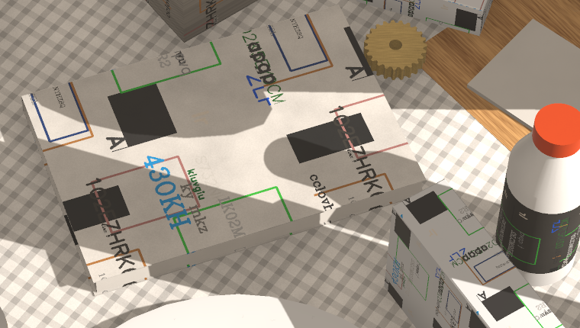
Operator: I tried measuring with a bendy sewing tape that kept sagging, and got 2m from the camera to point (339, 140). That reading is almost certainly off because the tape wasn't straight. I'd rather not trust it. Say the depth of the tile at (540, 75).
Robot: The depth of the tile at (540, 75) is 1.49m.
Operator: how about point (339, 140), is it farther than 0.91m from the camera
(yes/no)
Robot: yes
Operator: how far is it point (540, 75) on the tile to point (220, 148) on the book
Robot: A straight line from point (540, 75) on the tile to point (220, 148) on the book would be 0.22m long.
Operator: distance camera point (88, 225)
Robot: Point (88, 225) sits 1.41m from the camera.
